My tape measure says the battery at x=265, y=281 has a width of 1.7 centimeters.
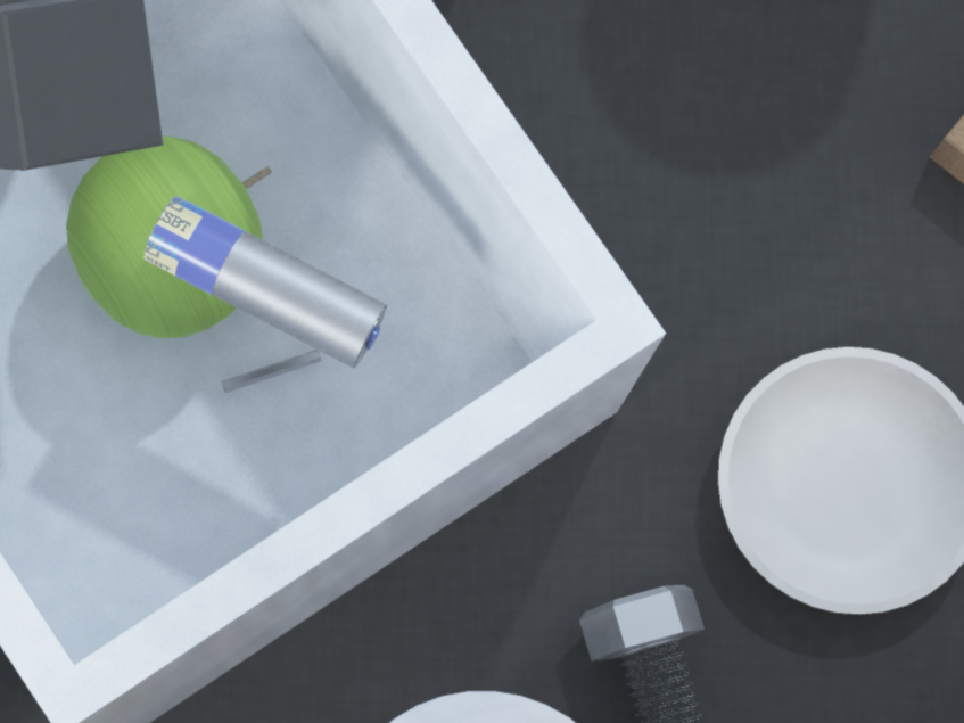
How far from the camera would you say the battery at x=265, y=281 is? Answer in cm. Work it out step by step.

Physical size ≈ 1.7 cm (your figure)
Opposite edges: (249, 314), (282, 250)
Size in the image = √((282 − 249)² + (314 − 250)²) = 72 px
Focal length ≈ 3130 px
Distance from the camera = focal length × physical size ÷ size in the image = 3130 × 1.7 ÷ 72 = 73.9 cm
